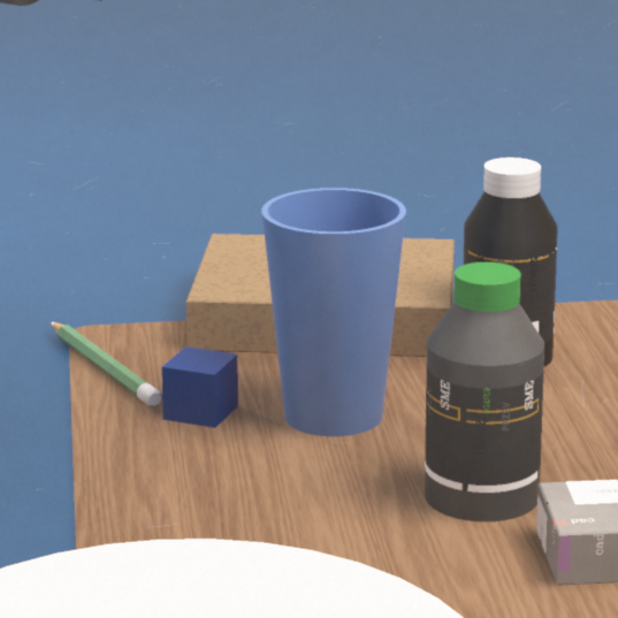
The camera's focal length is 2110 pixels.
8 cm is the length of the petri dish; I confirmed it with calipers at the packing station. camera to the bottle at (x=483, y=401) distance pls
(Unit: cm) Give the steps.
Physical span ~ 11.9 cm
Edges: (482, 521), (486, 263)
Span in the image = sqrt((486 - 482)**2 + (521 - 263)**2) = 258 px
Depth = focal length * physical span / span in the image = 2110 * 11.9 / 258 = 97.3 cm
